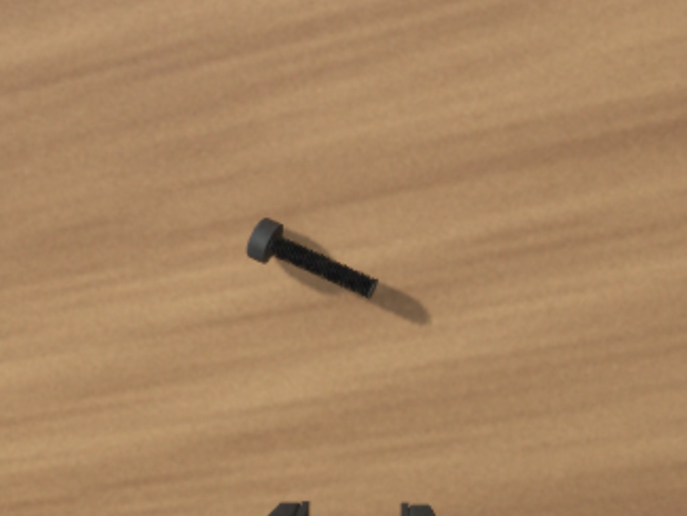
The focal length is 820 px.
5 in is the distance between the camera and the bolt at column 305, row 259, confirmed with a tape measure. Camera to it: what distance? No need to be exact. 5 in
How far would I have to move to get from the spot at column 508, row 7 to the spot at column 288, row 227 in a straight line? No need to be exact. approx. 2 in
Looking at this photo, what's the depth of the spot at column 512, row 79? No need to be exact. approx. 5 in
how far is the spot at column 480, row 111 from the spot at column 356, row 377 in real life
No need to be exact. approx. 2 in
